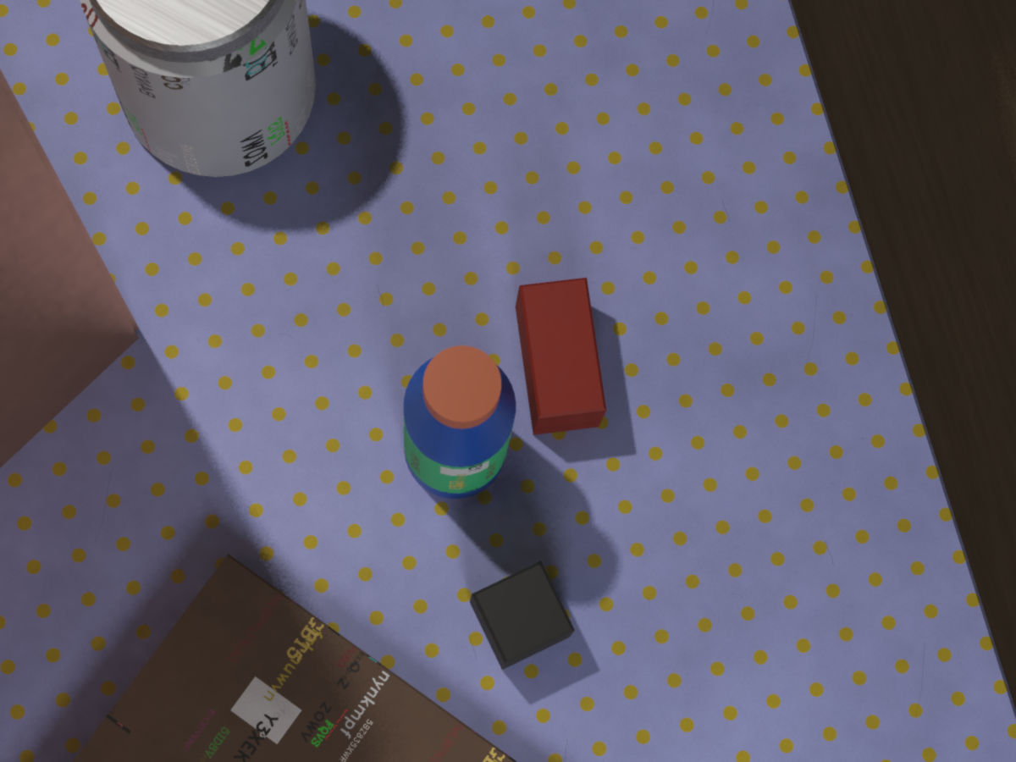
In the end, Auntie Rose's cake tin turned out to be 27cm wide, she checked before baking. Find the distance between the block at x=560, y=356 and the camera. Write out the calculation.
Actual span ≈ 6.6 cm
Edge pixels: (550, 282), (570, 429)
Apparent span = √((570 - 550)² + (429 - 282)²) = 148 px
Focal length ≈ 2000 px
Depth = focal length × actual span / apparent span = 2000 × 6.6 / 148 = 89.2 cm
